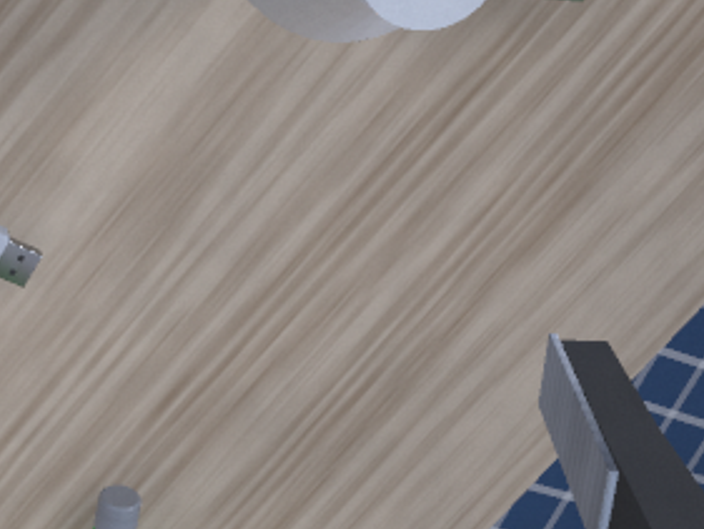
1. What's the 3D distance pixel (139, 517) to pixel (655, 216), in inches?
8.2
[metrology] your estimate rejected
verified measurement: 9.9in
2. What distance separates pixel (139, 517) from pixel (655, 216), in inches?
9.9
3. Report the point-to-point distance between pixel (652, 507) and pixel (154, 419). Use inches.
15.8
